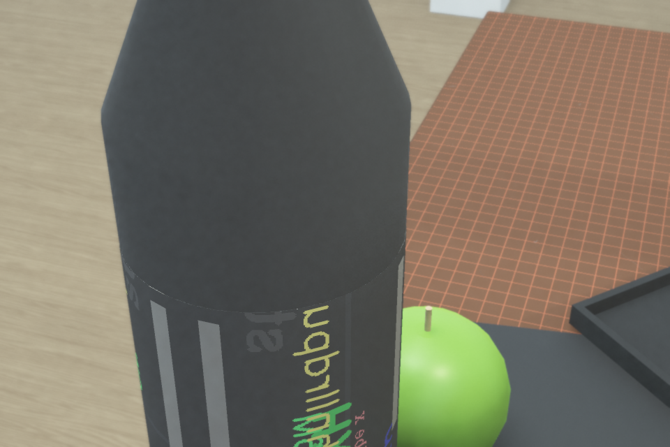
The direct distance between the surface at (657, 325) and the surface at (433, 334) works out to 0.147 m.
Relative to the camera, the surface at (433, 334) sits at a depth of 0.363 m.
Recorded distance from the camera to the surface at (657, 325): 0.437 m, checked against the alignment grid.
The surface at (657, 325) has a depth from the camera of 0.437 m.
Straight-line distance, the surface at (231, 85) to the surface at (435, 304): 0.275 m.
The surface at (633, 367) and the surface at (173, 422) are 0.229 m apart.
